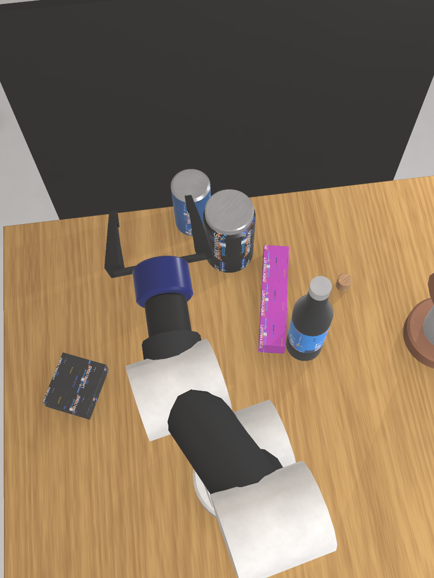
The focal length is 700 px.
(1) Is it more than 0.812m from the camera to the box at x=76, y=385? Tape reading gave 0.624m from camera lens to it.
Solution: No.
